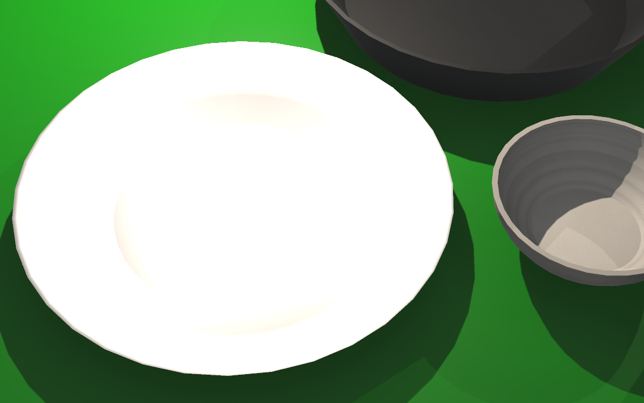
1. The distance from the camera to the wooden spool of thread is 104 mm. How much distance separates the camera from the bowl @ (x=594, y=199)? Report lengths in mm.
588 millimeters
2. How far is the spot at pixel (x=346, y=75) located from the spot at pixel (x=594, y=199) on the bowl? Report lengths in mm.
160 millimeters
